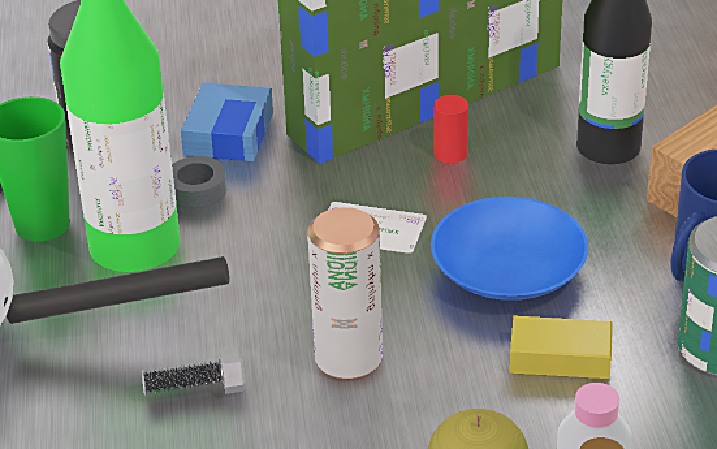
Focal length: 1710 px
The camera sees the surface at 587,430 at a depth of 115 centimeters.
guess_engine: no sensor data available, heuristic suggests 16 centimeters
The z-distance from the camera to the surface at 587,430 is 115 centimeters.
